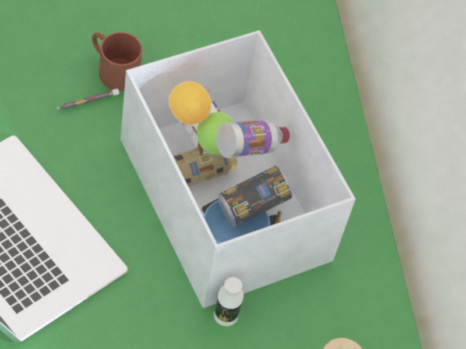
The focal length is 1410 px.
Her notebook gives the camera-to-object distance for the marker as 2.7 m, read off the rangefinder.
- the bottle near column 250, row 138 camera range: 2.46 m
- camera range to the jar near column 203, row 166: 2.59 m
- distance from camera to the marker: 2.7 m
